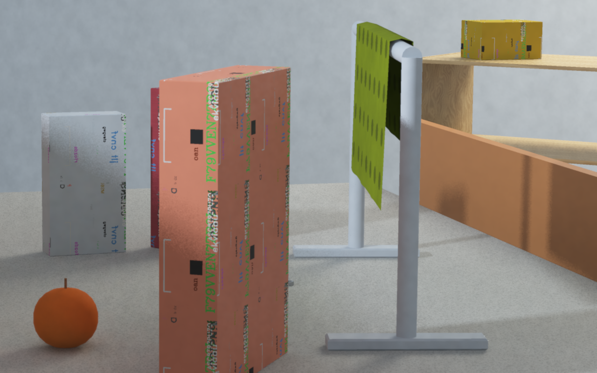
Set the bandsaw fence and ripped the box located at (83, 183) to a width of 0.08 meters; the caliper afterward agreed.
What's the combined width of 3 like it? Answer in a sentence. It works out to 0.24 meters.
